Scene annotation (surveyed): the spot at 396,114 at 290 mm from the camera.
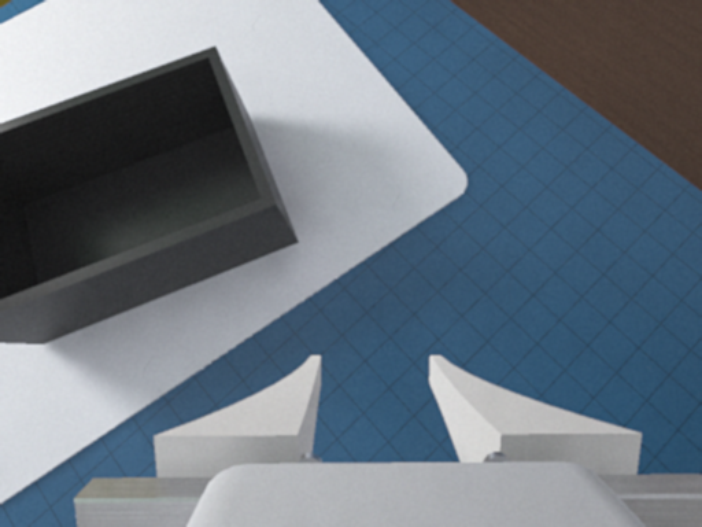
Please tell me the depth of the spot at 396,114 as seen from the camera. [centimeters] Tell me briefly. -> Depth: 29 centimeters.
